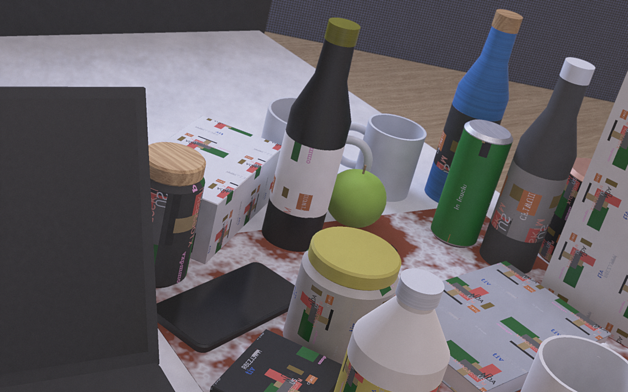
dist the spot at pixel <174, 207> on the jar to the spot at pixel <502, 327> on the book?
32.2 centimeters
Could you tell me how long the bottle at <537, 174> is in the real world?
22.3 centimeters
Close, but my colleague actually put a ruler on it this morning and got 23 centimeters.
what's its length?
23 centimeters
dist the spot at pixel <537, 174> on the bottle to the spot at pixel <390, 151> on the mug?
18.4 centimeters
